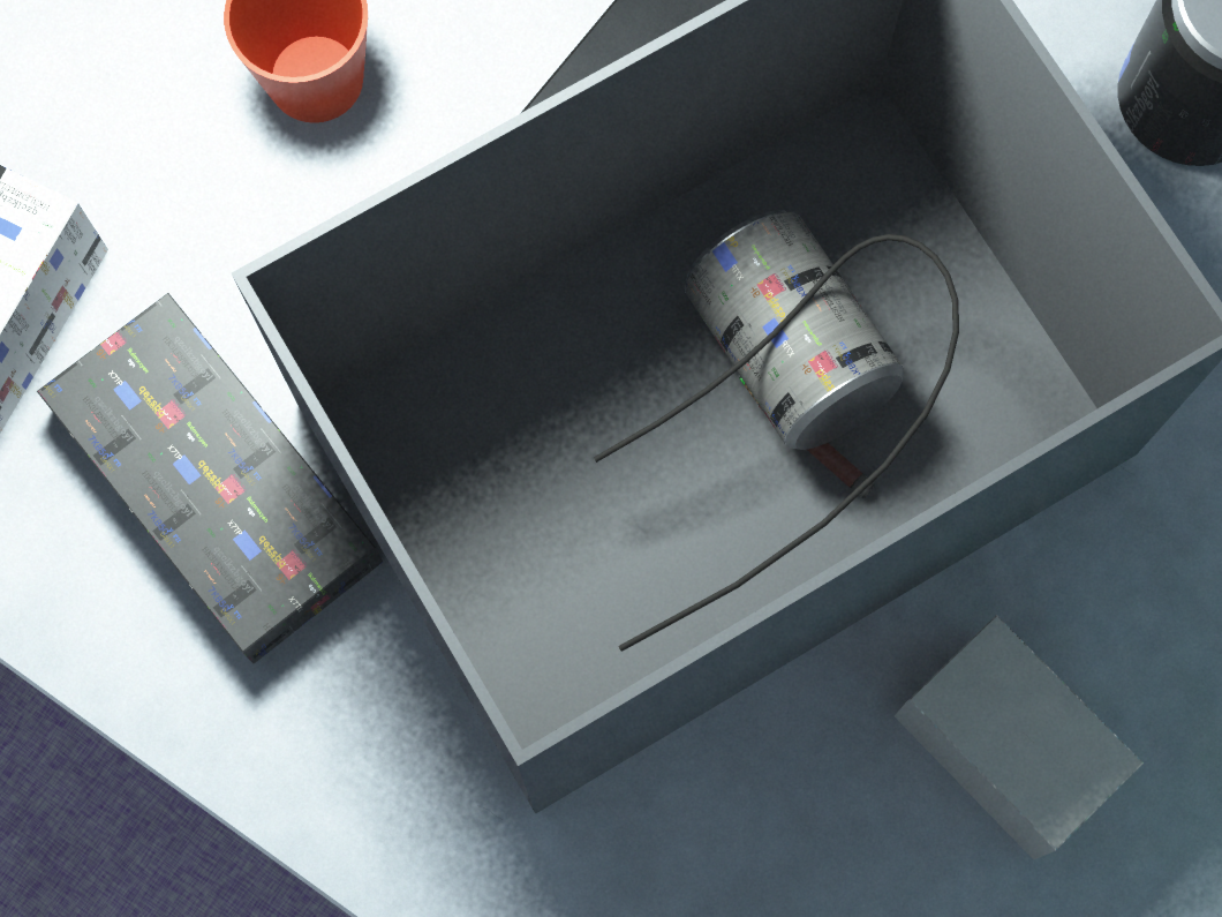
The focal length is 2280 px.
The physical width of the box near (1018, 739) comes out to 4 in.
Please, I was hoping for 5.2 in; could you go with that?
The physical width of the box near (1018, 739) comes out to 4 in.
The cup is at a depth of 51 in.
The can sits 46.1 in from the camera.
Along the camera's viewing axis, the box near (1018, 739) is 45 in out.
